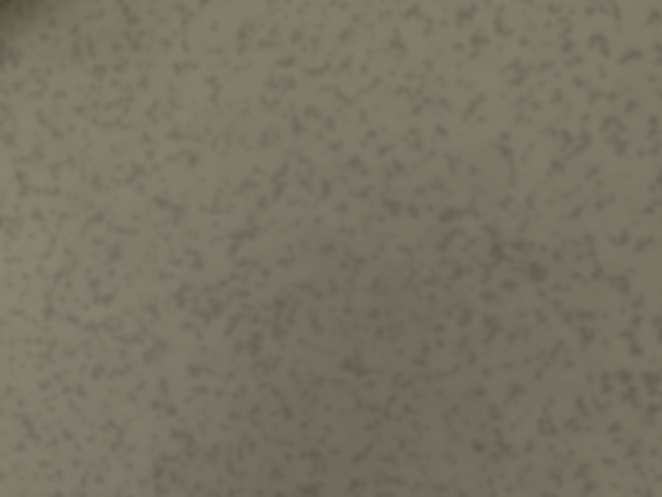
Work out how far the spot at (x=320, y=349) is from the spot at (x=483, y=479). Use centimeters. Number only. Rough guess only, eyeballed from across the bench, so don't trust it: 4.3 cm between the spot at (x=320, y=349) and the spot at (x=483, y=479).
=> 2.8
